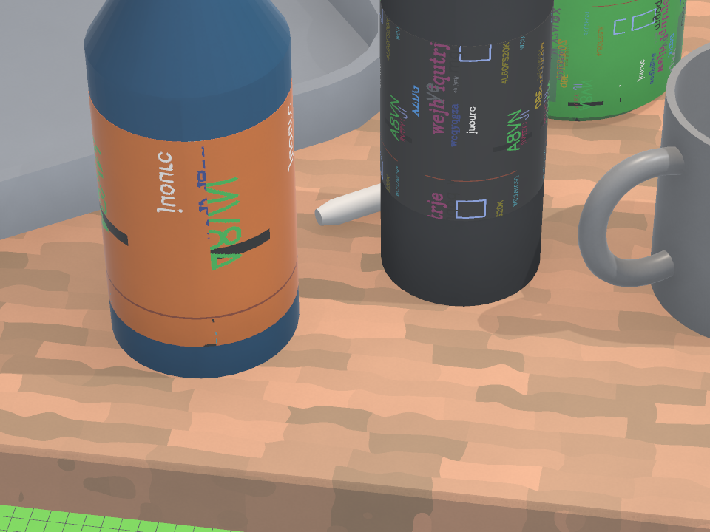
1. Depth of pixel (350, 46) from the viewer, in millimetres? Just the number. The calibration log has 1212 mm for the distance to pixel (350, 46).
1212
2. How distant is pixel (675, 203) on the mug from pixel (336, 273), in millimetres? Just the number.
161
